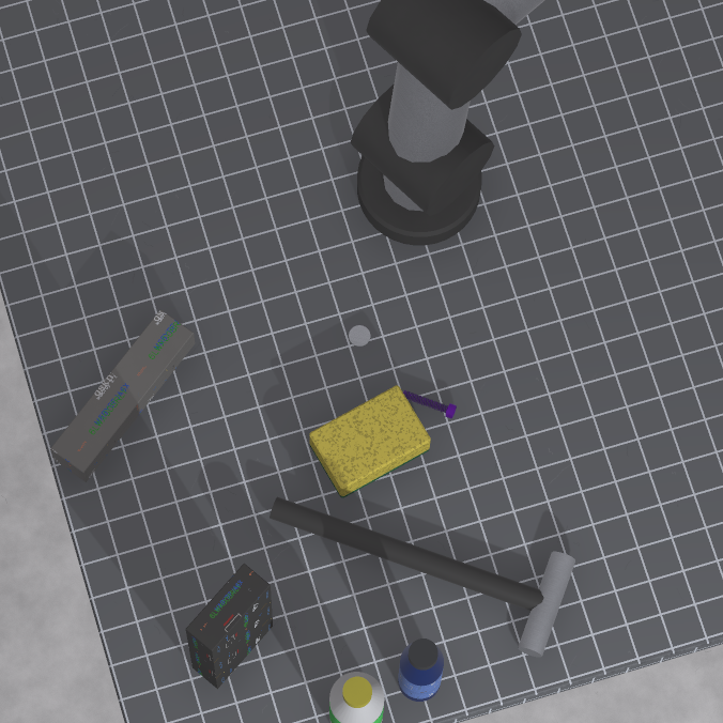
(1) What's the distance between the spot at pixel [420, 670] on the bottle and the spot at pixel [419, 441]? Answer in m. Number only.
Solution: 0.28
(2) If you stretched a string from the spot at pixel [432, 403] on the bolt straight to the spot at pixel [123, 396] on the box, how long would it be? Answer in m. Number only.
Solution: 0.33
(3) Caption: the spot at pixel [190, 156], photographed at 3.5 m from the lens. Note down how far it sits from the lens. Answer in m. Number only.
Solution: 3.5
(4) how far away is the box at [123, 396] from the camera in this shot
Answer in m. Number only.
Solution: 3.37
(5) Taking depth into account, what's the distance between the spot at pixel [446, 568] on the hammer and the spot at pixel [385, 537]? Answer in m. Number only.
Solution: 0.07
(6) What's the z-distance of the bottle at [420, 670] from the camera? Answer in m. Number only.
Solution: 3.21
